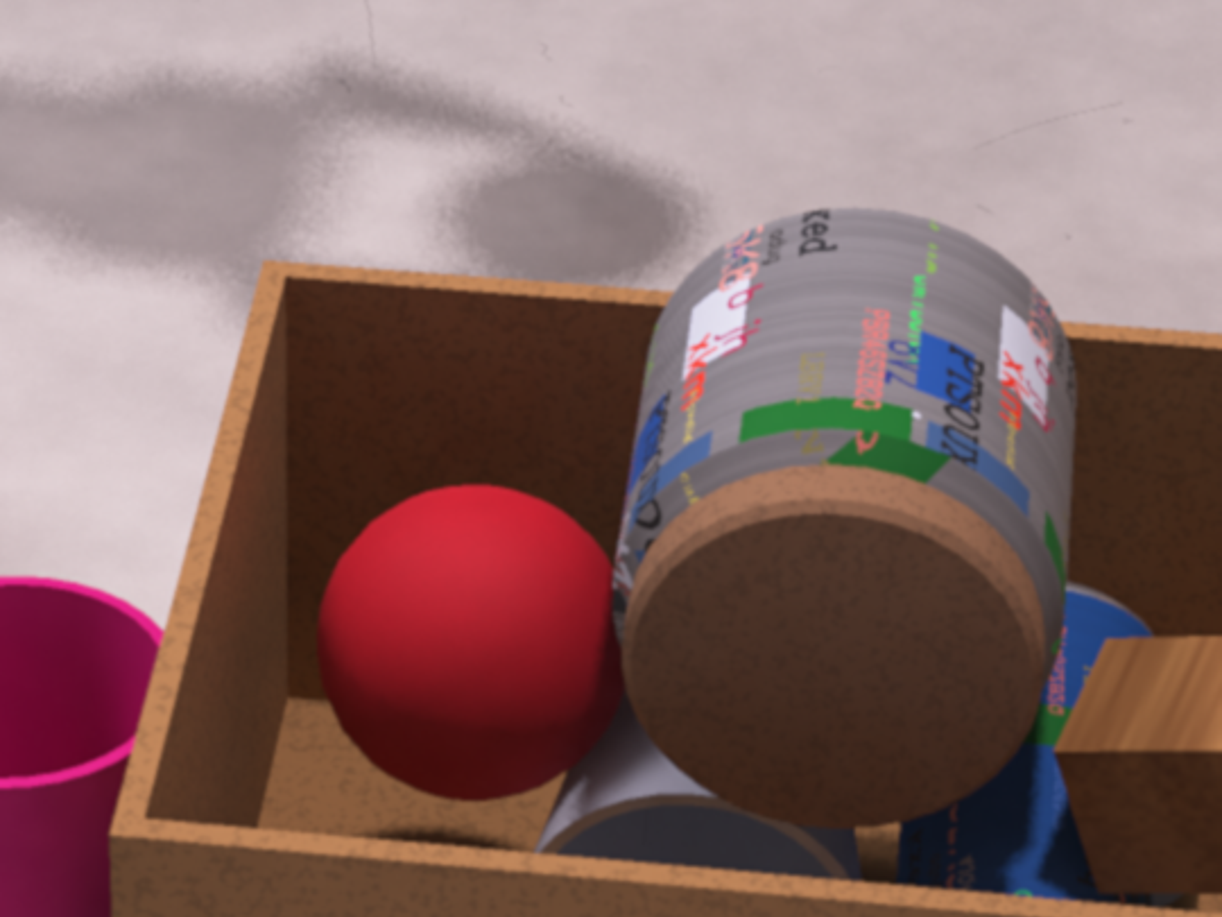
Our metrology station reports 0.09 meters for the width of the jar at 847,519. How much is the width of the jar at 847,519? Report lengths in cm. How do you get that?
Actual span ≈ 9.0 cm (your figure)
There's nothing to calculate: the width is 9.0 cm.
